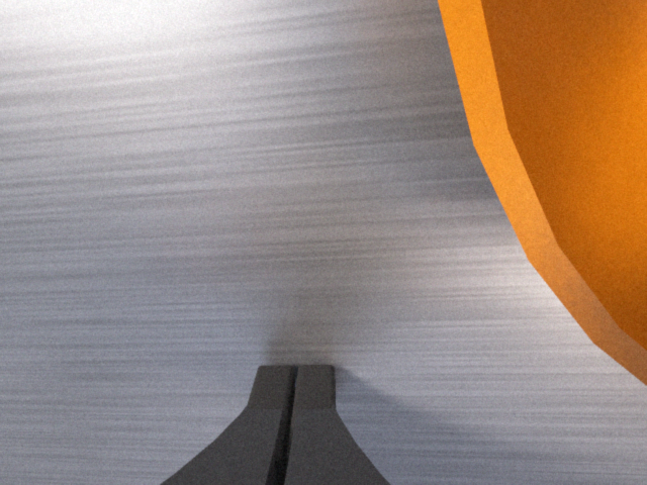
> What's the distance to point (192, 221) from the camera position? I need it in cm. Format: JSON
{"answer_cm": 8.1}
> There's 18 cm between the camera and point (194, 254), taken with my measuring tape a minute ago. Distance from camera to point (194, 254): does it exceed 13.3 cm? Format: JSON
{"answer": true}
